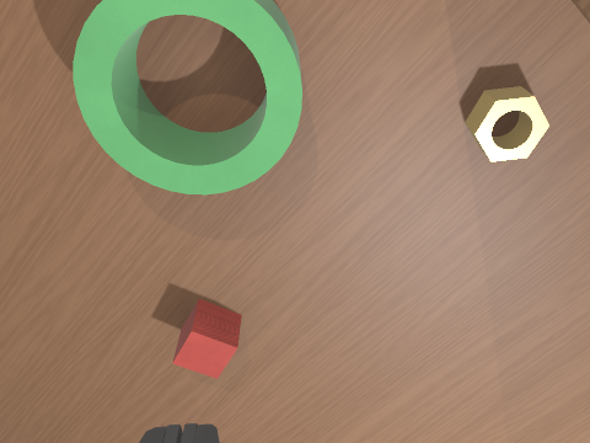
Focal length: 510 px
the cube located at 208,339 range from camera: 360 mm
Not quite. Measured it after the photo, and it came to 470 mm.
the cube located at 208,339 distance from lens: 470 mm
